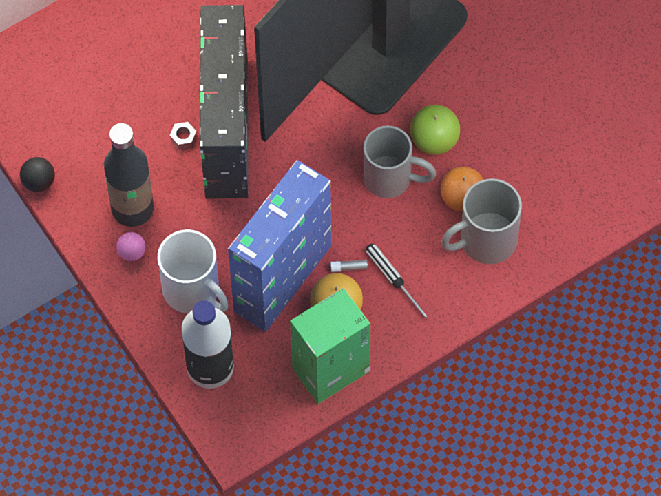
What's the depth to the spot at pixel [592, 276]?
About 5.37 metres.
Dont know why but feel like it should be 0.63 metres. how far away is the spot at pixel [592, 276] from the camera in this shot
About 5.37 metres.
